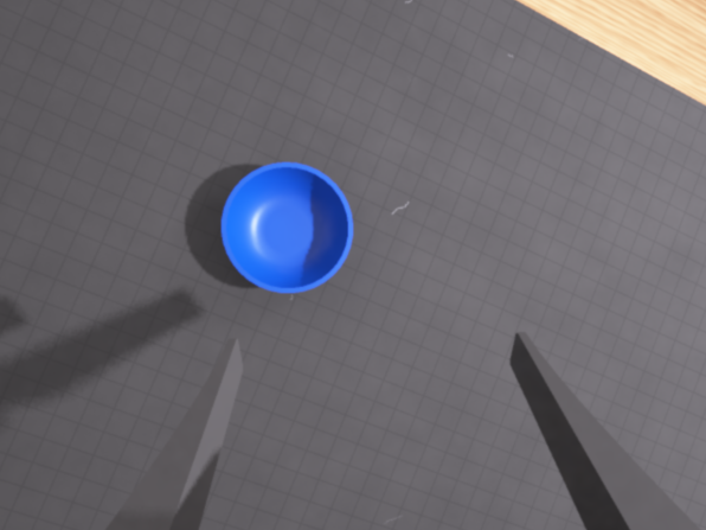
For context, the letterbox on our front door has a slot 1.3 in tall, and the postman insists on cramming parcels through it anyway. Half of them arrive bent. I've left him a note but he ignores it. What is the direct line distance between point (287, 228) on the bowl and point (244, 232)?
about 1.2 in

